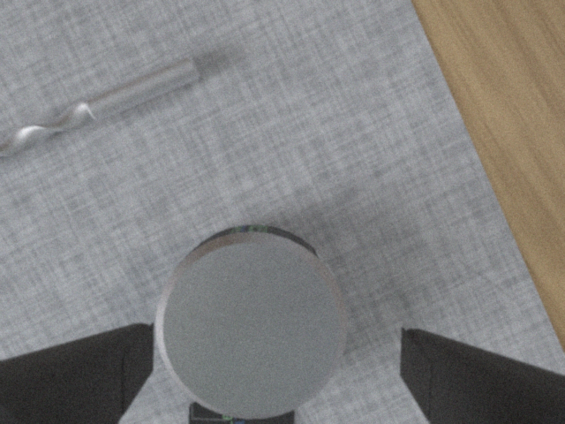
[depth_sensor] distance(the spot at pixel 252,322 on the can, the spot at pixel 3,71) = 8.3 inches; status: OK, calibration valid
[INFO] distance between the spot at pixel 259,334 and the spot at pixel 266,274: 1.3 inches
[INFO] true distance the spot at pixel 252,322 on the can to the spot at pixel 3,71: 8.3 inches
